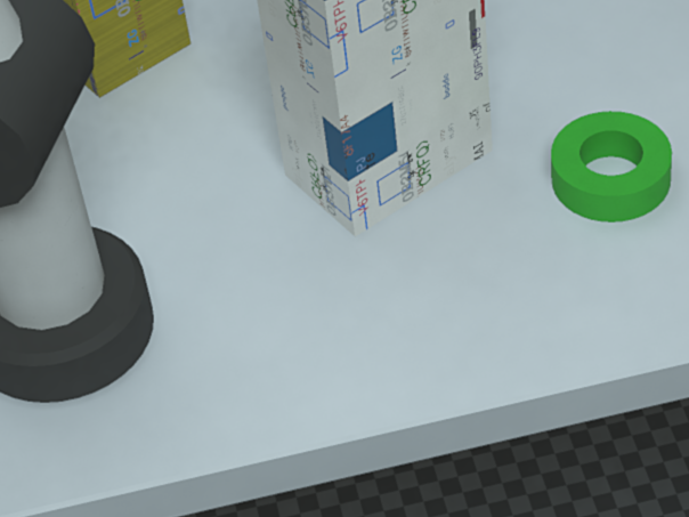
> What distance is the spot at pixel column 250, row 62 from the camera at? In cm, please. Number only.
108.5
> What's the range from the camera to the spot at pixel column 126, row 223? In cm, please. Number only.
101
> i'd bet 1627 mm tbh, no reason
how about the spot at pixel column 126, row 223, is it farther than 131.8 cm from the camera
No
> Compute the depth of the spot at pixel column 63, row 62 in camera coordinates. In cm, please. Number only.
83.5
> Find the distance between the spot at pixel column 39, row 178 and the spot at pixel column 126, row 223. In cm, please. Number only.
15.7
